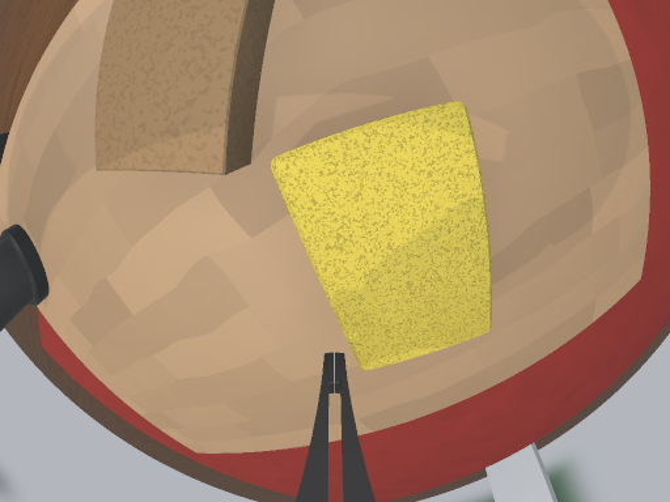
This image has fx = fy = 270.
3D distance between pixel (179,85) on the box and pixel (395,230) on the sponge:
9.8cm
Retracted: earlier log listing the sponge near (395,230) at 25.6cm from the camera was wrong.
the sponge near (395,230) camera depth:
9.5cm
